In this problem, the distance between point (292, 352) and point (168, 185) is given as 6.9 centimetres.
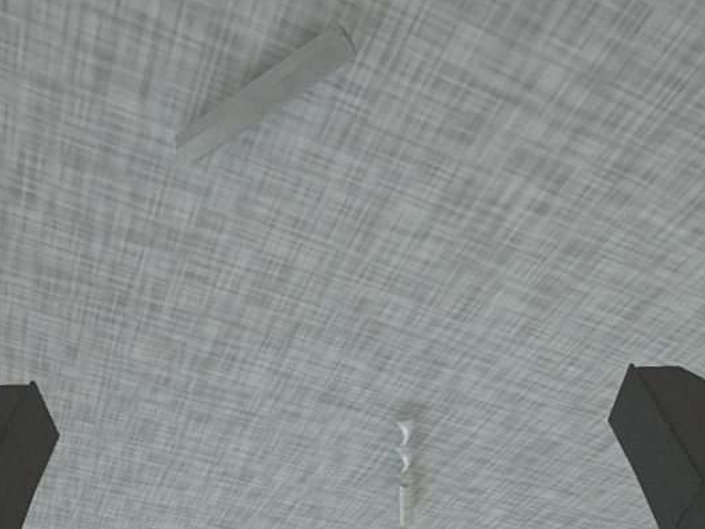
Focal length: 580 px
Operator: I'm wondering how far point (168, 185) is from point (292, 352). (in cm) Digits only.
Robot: 6.9
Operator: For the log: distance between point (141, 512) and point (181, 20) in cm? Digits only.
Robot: 21
